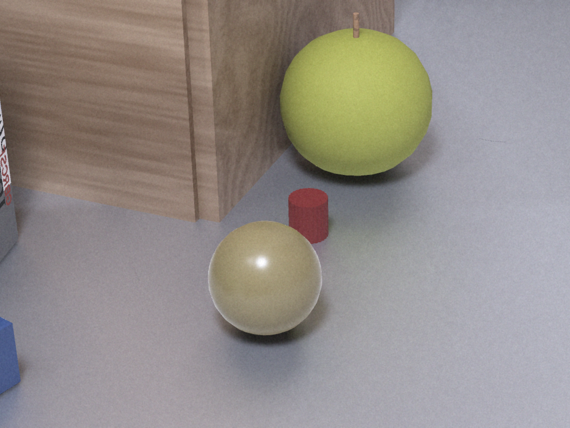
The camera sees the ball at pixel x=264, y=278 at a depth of 49.5 cm.
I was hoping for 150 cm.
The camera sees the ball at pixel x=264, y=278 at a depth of 49.5 cm.
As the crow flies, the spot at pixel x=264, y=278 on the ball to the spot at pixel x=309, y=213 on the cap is 7.6 cm.
